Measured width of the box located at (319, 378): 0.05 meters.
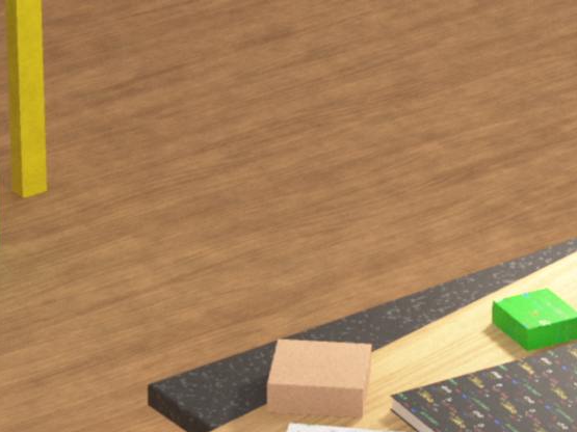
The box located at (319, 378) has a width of 0.05 meters.
